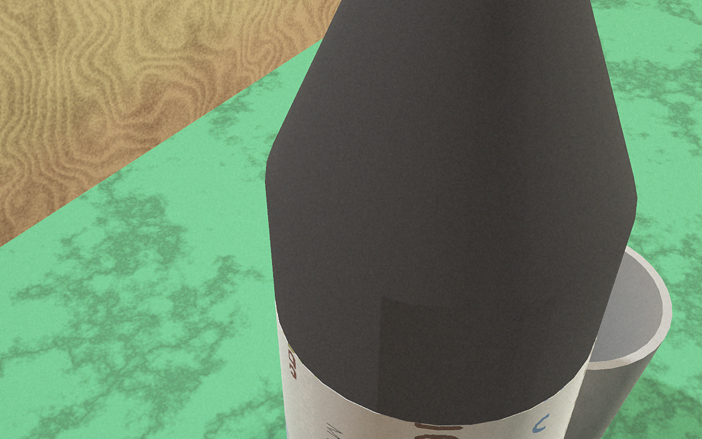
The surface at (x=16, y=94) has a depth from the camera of 42.5 cm.
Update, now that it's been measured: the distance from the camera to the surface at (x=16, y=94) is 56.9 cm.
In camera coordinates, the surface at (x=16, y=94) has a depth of 56.9 cm.
